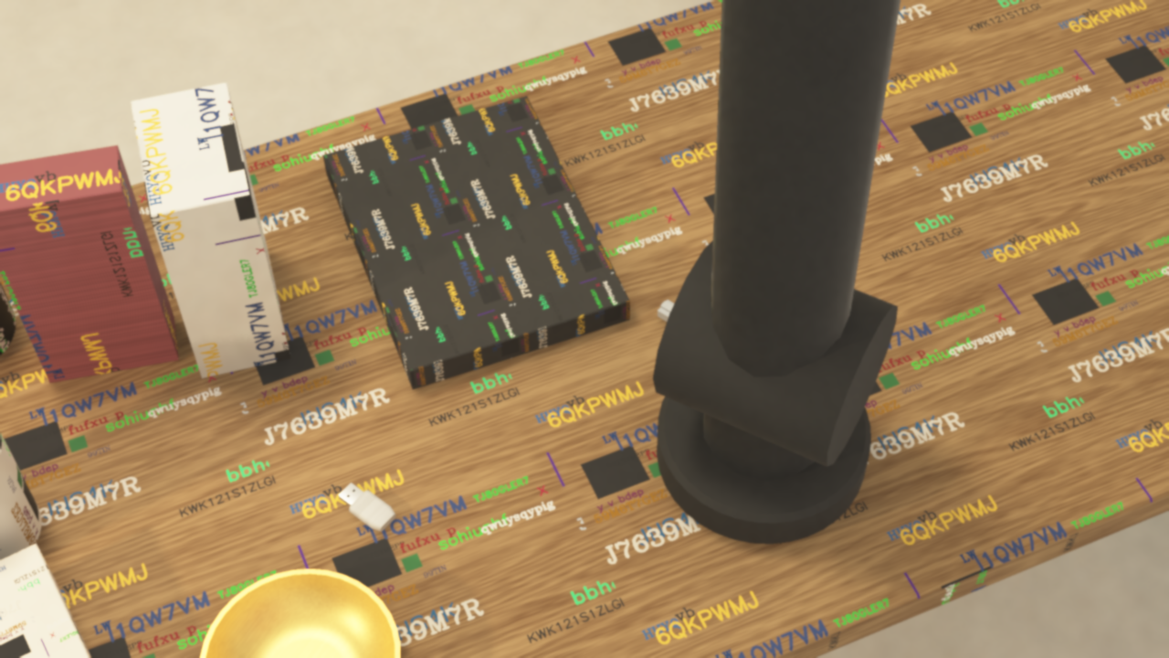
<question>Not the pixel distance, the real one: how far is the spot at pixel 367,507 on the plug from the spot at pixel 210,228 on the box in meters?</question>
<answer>The spot at pixel 367,507 on the plug and the spot at pixel 210,228 on the box are 0.203m apart.</answer>
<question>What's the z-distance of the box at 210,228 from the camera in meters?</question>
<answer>The box at 210,228 sits 1.091m from the camera.</answer>
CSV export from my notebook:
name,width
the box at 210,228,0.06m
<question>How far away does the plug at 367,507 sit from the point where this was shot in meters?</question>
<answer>The camera depth at the plug at 367,507 is 1.095m.</answer>
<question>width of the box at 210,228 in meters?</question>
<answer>The span of the box at 210,228 from edge to edge is 0.06m.</answer>
